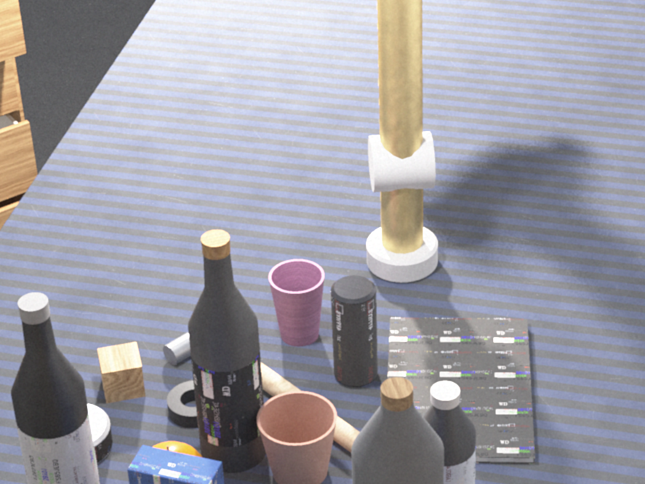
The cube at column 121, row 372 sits 6.7 feet from the camera.
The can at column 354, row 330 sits 6.6 feet from the camera.
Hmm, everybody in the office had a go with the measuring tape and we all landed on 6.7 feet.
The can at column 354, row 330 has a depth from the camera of 6.7 feet.
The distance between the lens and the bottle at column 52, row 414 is 5.9 feet.
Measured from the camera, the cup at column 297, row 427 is 6.5 feet away.
